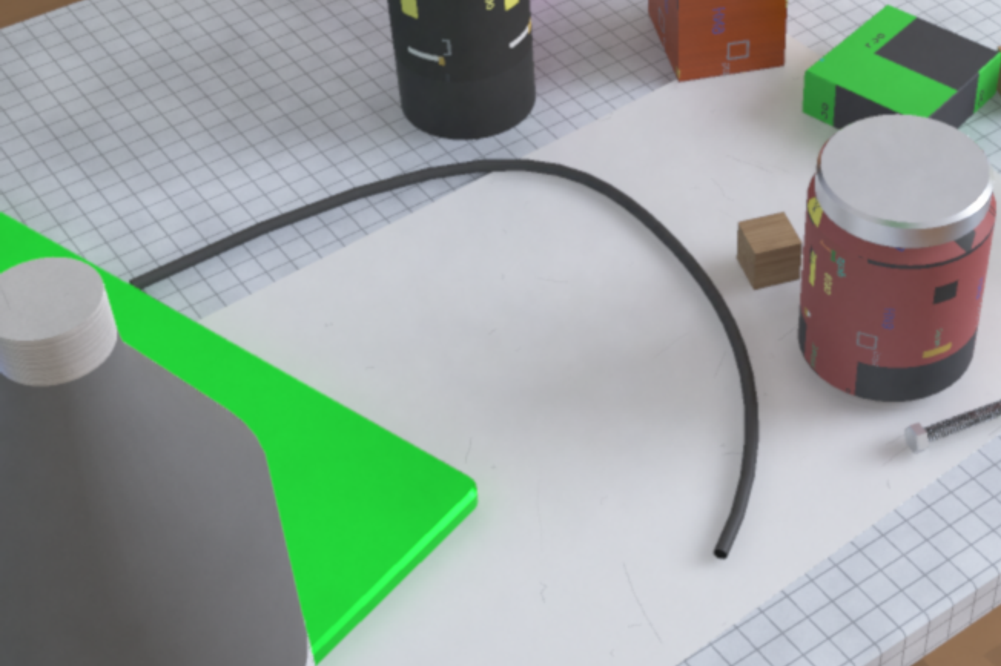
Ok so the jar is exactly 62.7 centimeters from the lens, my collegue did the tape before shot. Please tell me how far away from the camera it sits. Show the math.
Depth ≈ 62.7 cm (given)
There's nothing to calculate: the depth is 62.7 cm.
